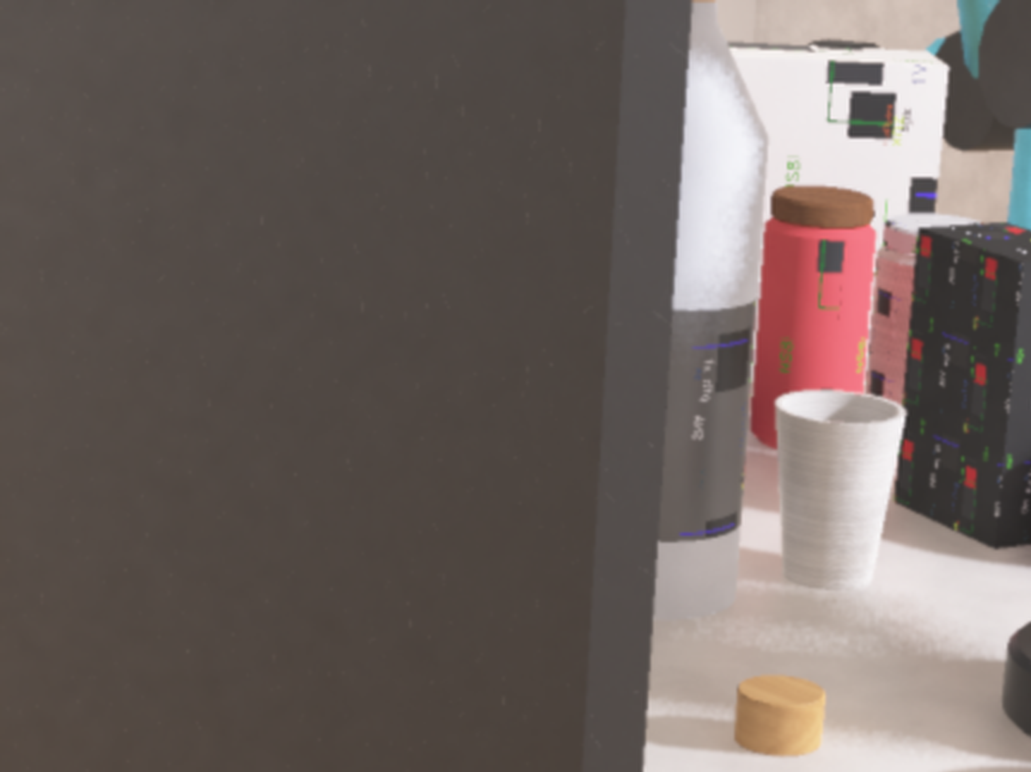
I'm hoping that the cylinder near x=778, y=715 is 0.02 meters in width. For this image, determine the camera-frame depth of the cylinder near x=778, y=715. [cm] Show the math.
Real size ≈ 3.7 cm
Edges: (735, 712), (821, 719)
Apparent size = √((821 − 735)² + (719 − 712)²) = 86 px
Focal length ≈ 2960 px
Distance = focal length × real size ÷ apparent size = 2960 × 3.7 ÷ 86 = 127.3 cm
